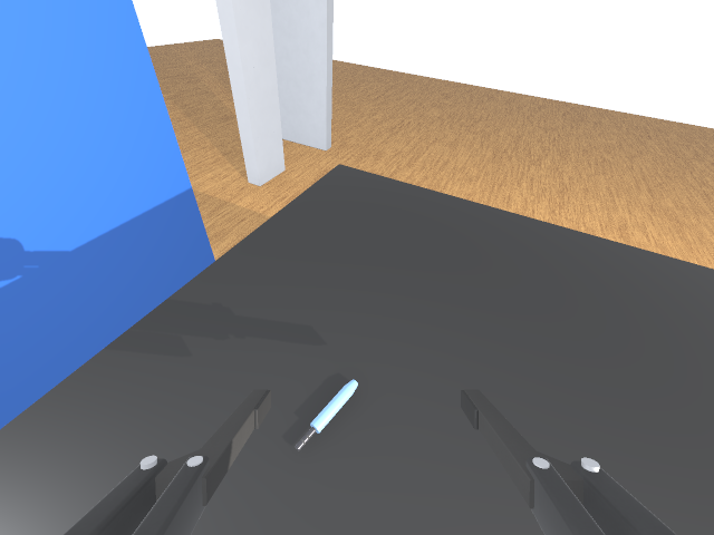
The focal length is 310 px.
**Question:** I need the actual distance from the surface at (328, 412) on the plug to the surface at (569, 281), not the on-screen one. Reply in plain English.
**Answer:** Roughly 261 mm in a straight line.

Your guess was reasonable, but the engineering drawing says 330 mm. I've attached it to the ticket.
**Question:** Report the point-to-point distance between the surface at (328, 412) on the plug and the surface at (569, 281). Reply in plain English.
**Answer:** I get 330 mm.

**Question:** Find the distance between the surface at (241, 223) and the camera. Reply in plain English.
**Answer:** It's 1754 mm away.

